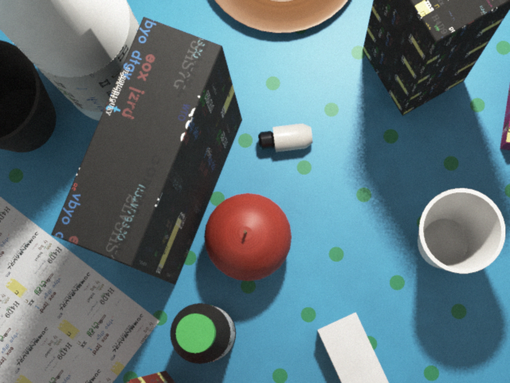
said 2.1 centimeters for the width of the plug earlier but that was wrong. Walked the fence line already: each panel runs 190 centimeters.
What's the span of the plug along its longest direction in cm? Roughly 4.7 centimeters.
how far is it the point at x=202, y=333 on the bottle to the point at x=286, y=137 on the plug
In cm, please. Close to 20.5 centimeters.
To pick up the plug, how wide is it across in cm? My estimate is 2.2 centimeters.
